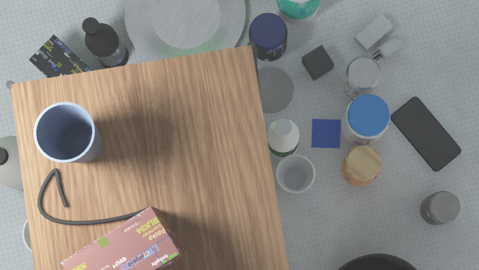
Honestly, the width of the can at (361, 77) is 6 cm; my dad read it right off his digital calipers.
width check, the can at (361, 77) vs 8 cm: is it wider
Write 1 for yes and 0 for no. 0
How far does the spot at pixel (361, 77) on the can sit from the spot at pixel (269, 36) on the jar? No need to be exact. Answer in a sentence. I get 19 cm.
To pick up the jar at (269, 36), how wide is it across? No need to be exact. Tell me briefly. 7 cm wide.
